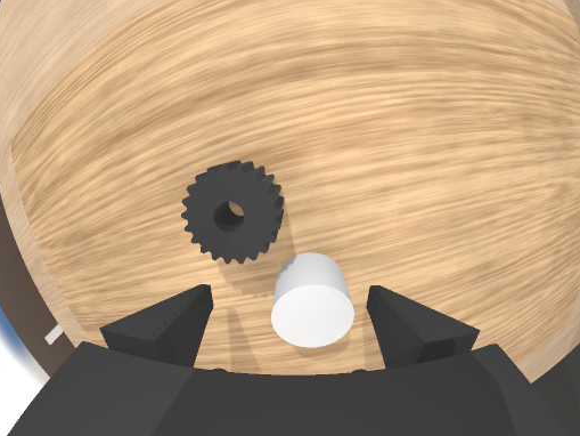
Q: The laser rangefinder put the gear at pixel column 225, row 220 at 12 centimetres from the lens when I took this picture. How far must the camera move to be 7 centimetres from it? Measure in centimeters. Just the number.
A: 5
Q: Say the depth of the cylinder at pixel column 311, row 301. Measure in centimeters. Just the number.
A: 11.1
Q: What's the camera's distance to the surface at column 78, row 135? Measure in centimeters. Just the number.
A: 12.1
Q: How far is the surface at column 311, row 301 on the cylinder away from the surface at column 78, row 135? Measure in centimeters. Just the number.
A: 19.5
